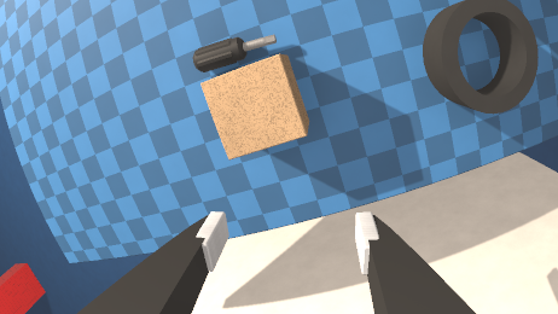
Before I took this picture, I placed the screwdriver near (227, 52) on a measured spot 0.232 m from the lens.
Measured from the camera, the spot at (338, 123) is 0.259 m away.
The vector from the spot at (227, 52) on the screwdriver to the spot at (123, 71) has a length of 0.121 m.
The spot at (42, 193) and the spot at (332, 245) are 0.545 m apart.
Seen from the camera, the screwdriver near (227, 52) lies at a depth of 0.232 m.
